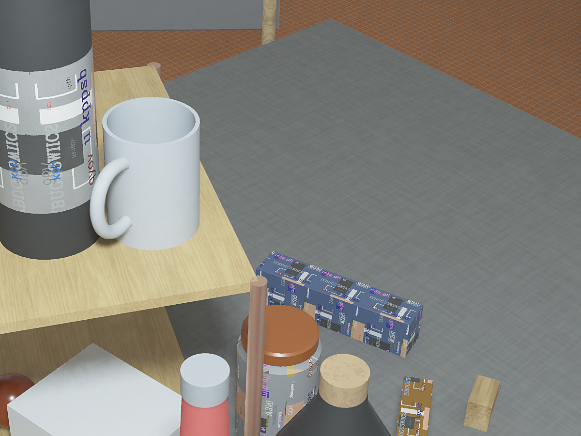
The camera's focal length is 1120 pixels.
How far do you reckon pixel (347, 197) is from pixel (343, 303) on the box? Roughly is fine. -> Around 26 cm.
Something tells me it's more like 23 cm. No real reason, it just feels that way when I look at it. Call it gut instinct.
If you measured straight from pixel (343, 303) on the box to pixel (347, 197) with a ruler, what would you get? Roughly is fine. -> That's roughly 26 cm.
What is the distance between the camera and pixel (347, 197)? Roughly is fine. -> Somewhere near 138 cm.
